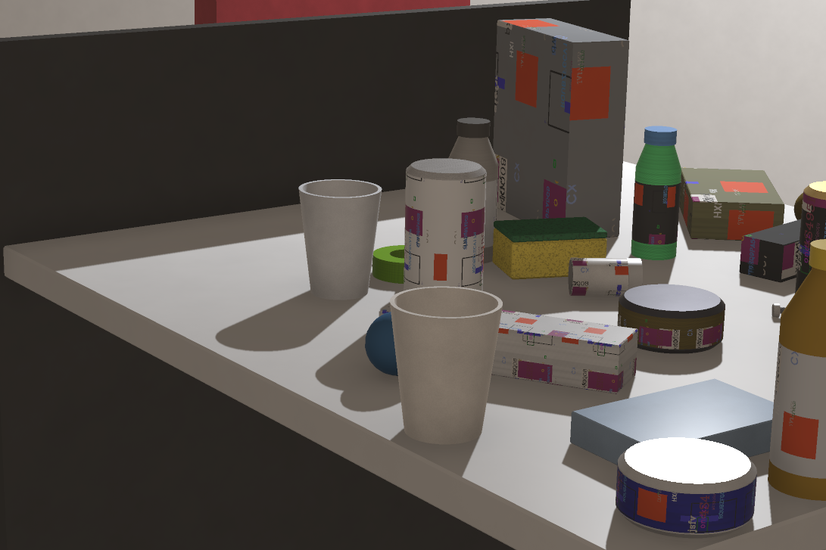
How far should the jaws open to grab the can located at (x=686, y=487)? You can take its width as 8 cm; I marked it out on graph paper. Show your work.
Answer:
True size ≈ 8.0 cm (as stated)
There's nothing to calculate: the width is 8.0 cm.
